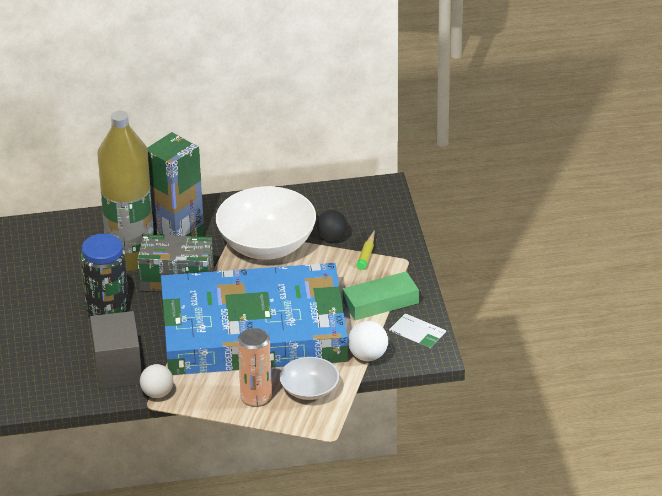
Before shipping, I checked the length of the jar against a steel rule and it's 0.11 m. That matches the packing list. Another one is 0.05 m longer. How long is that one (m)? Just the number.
0.16
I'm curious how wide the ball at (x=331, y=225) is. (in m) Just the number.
0.04
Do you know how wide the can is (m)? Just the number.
0.04
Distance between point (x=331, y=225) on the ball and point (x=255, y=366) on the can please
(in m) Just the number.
0.35
